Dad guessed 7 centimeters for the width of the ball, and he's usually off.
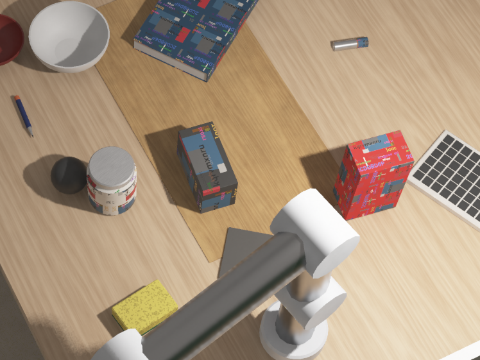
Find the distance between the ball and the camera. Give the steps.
True size ≈ 6.2 cm
Endpoints: (51, 175), (86, 175)
Apparent size = 86 − 51 = 35 px
Focal length ≈ 1270 px
Depth = focal length × true size / apparent size = 1270 × 6.2 / 35 = 225.0 cm
